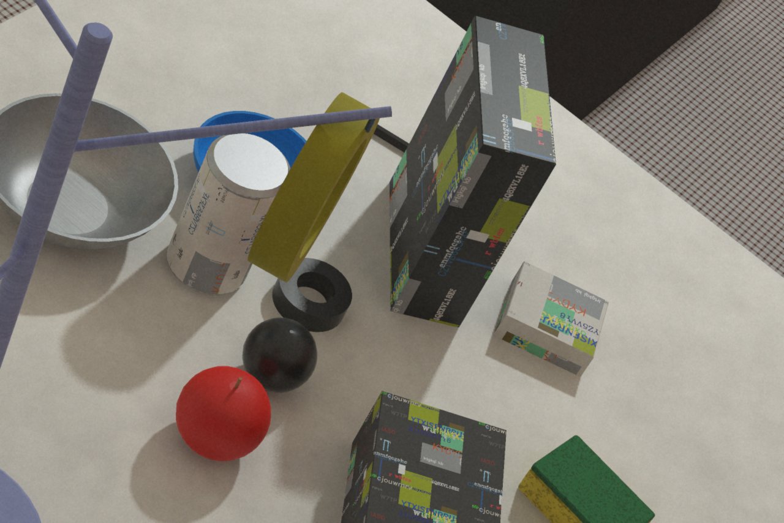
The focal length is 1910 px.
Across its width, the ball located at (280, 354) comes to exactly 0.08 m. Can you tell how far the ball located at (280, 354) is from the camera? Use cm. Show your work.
Real span ≈ 8.0 cm (as stated)
Opposite edges: (254, 328), (306, 380)
Apparent span = √((306 - 254)² + (380 - 328)²) = 74 px
Distance from the camera = focal length · real span / apparent span = 1910 · 8.0 / 74 = 206.5 cm
